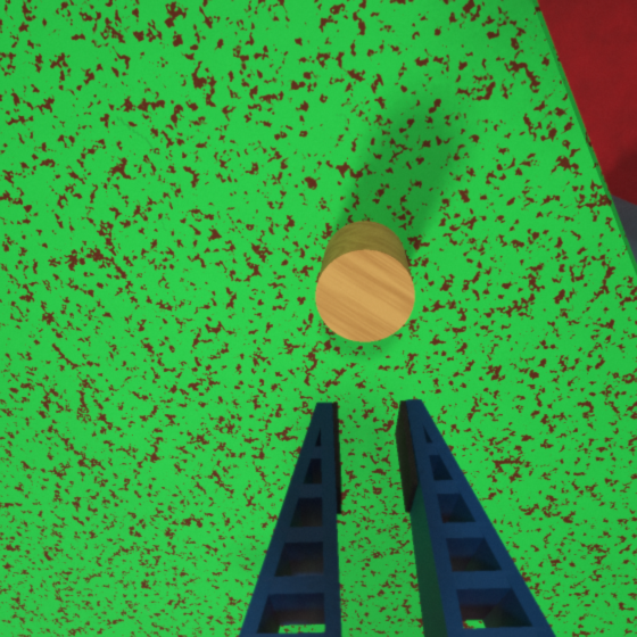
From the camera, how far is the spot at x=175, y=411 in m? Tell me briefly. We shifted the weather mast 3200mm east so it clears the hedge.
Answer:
0.232 m.
